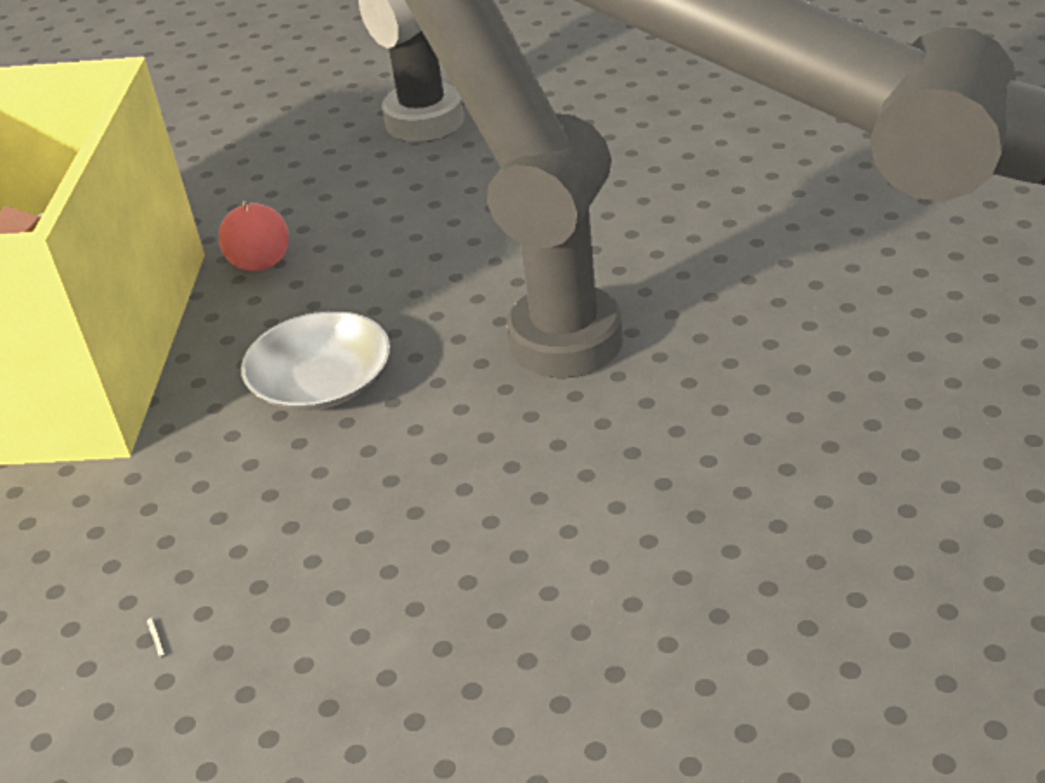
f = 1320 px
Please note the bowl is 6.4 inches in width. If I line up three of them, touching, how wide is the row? 19.2 inches
